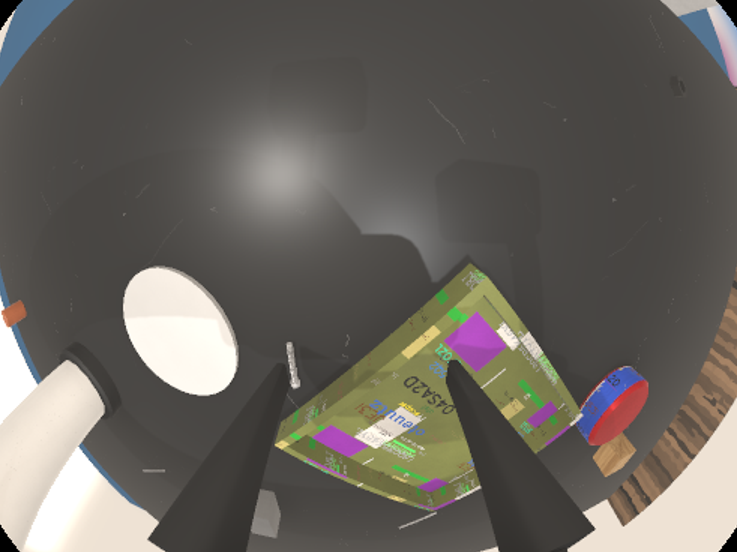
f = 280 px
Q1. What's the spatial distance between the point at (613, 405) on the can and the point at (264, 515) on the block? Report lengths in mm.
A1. 347

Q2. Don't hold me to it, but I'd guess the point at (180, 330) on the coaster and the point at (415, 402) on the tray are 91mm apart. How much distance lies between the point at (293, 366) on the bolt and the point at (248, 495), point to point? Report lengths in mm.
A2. 92

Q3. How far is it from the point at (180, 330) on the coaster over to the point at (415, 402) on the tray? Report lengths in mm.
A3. 165

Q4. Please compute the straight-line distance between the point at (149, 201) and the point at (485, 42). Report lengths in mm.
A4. 217

